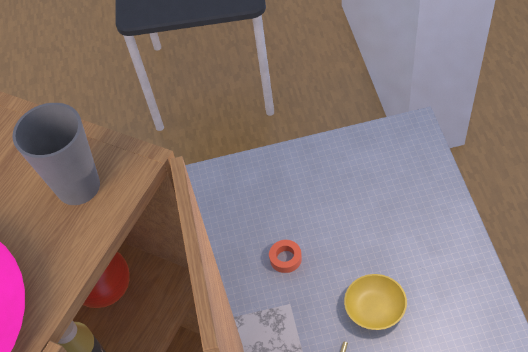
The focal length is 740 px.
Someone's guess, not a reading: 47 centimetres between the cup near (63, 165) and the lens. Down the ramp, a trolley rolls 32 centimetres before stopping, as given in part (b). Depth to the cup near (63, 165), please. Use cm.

It's 70 centimetres away.

